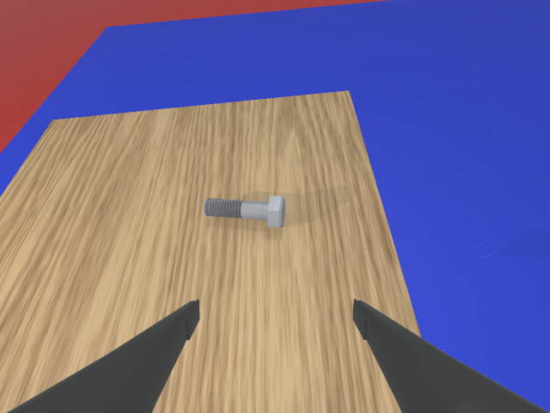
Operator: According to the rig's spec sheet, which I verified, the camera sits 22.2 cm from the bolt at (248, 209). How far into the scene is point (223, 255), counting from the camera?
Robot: It's 22.2 cm away.
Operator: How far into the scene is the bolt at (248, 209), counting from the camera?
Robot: That's 22.2 cm.
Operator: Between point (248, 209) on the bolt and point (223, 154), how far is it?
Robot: It comes to 9.3 cm.
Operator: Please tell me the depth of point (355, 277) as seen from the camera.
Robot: The camera is 20.2 cm from point (355, 277).
